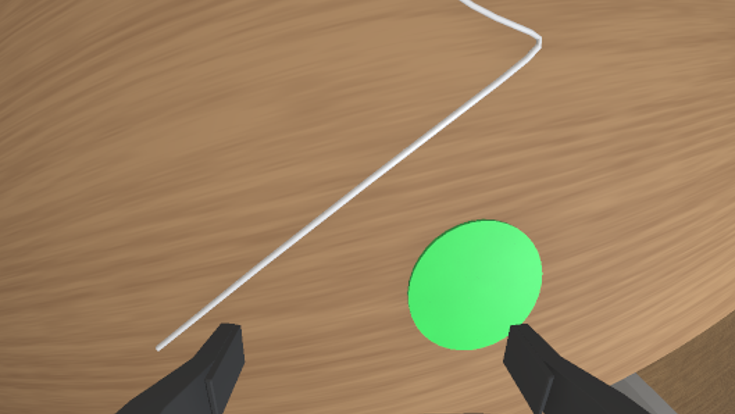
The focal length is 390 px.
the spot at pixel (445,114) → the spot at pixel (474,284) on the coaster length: 108 millimeters
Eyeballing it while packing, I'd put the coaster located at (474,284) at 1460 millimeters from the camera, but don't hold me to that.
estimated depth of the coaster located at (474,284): 241 millimeters
